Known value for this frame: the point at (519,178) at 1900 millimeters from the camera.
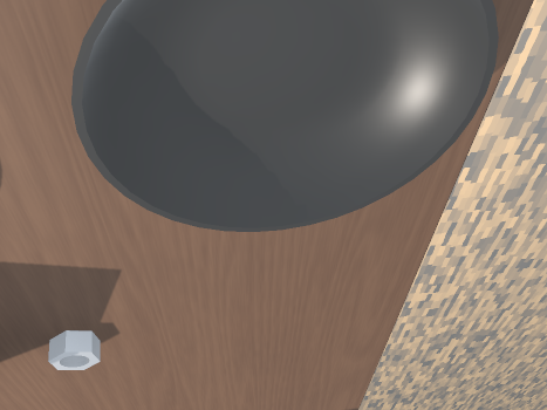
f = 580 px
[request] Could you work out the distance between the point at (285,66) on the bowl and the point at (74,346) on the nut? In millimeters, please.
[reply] Straight line: 227 millimeters.
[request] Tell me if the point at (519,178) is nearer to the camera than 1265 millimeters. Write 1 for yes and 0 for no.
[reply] 0
